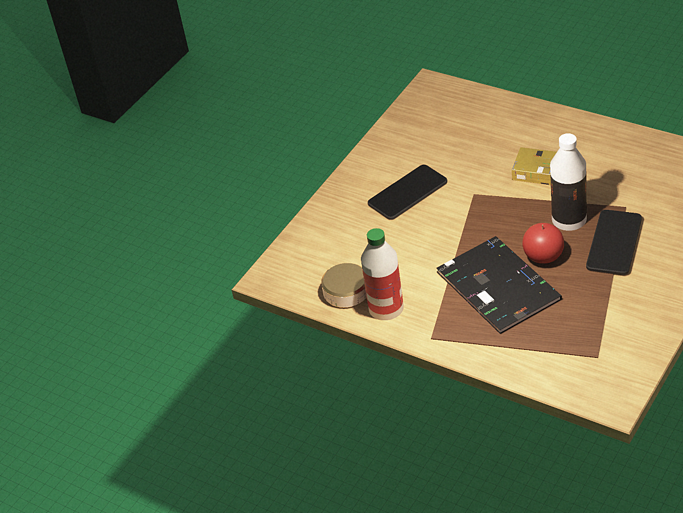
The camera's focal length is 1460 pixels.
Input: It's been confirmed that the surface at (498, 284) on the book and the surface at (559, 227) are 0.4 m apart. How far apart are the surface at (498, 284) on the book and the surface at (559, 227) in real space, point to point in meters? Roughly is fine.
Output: From what you told me, 0.4 m.
